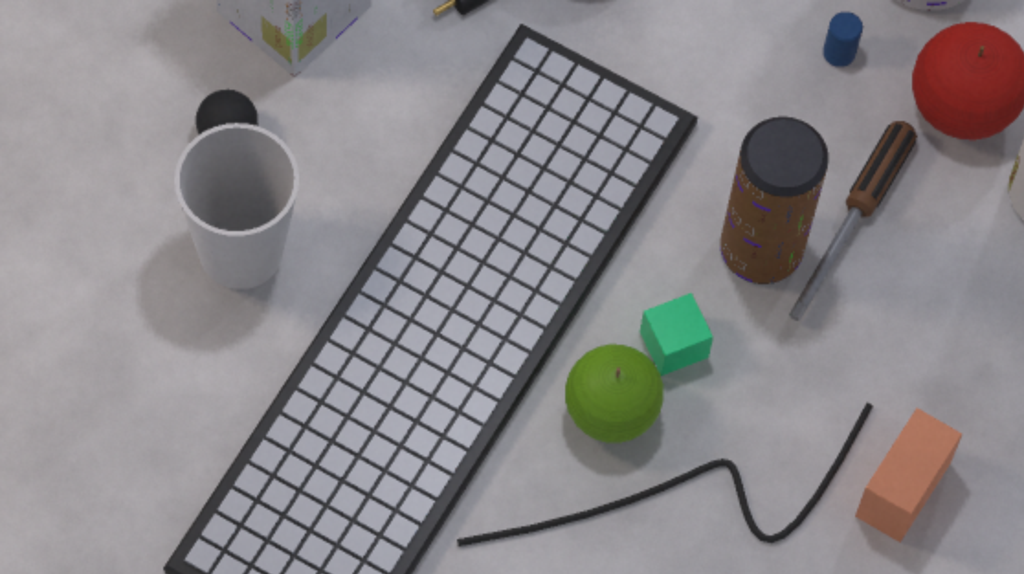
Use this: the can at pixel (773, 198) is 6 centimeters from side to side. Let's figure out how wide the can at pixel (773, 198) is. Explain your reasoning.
Physical span = 6.0 cm (your figure)
So the width is 6.0 cm.
